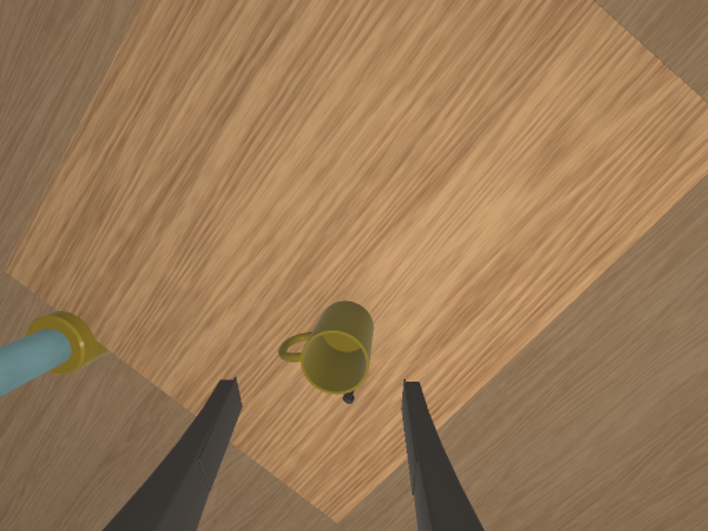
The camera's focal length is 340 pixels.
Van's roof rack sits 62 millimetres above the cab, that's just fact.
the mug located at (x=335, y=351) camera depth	440 millimetres
